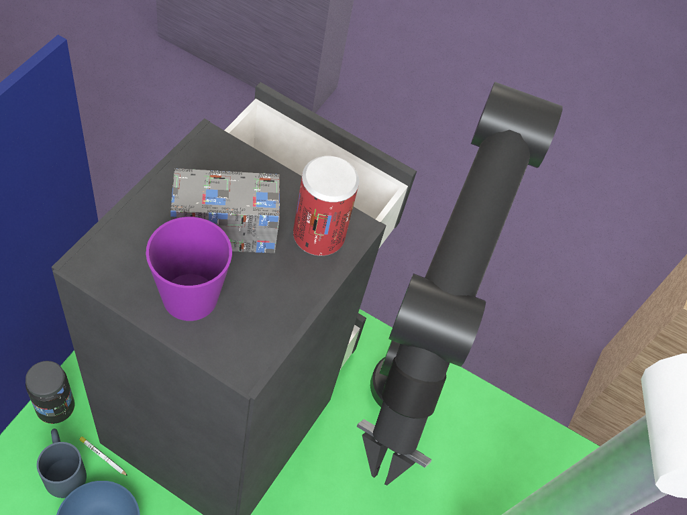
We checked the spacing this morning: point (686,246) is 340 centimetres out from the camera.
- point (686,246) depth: 340 centimetres
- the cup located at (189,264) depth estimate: 117 centimetres
